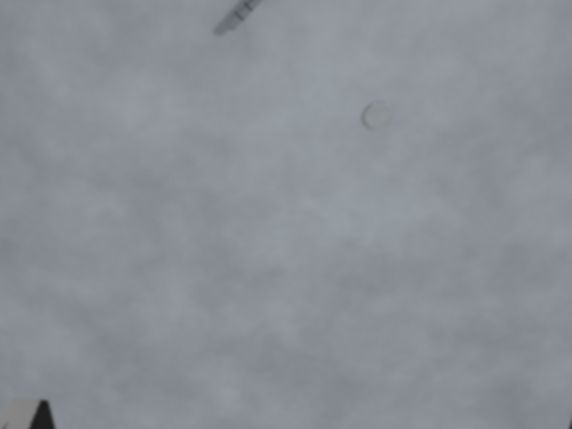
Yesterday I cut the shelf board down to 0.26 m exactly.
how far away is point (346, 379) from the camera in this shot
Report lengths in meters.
0.51 m
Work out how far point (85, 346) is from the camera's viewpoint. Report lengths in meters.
0.48 m
